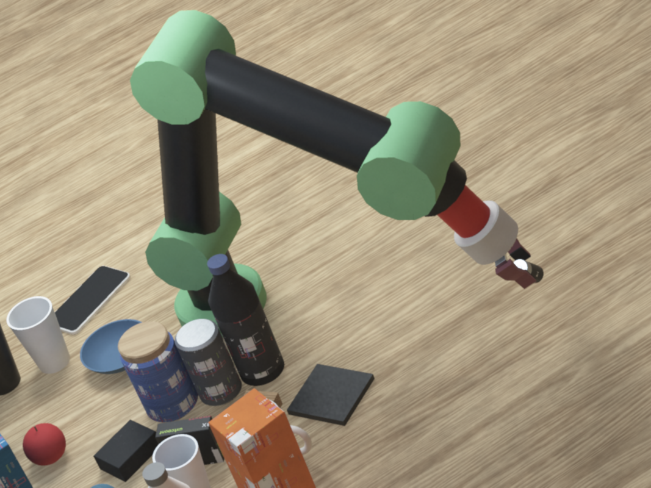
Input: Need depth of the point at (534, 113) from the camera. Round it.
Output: 2.8 m
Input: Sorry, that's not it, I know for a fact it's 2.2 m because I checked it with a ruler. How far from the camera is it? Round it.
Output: 2.2 m
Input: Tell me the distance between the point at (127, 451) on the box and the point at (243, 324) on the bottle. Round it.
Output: 0.2 m
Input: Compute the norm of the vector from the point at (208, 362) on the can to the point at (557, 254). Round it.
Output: 0.4 m
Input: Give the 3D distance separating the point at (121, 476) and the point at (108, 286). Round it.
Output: 0.3 m
